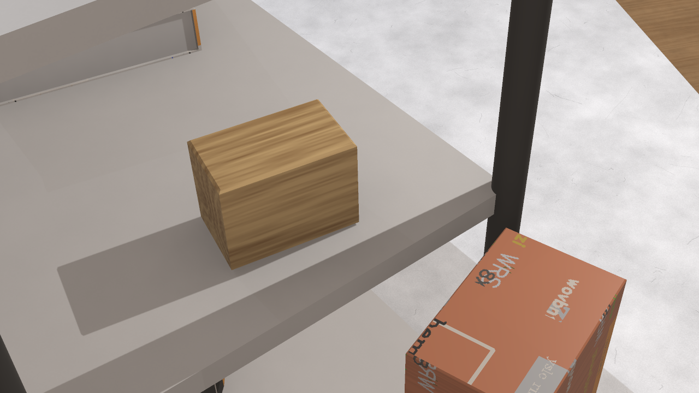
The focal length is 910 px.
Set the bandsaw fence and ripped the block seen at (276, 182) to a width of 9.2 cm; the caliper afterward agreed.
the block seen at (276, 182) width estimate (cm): 9.2
